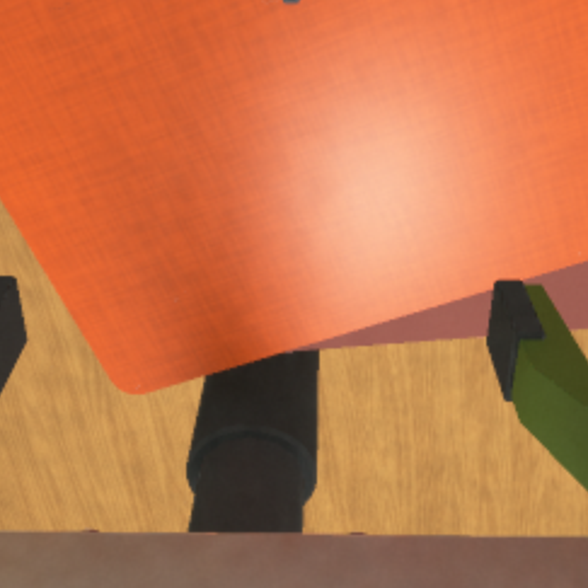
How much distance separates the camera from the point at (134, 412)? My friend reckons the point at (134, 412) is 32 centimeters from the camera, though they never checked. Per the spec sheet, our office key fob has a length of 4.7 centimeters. 164.4 centimeters.
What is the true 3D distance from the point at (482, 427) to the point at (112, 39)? 135.6 centimeters.
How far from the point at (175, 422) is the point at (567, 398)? 155.6 centimeters.
